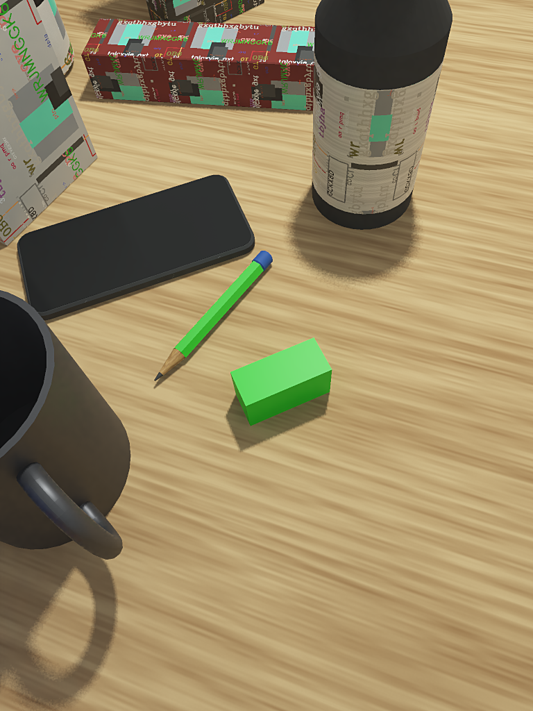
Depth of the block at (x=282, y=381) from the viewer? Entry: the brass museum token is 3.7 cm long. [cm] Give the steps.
True size: about 5.1 cm
Endpoints: (238, 399), (327, 361)
Apparent size = sqrt((327 - 238)^2 + (399 - 361)^2) = 97 px
Focal length: about 560 px
Distance = focal length * true size / apparent size = 560 * 5.1 / 97 = 29.4 cm
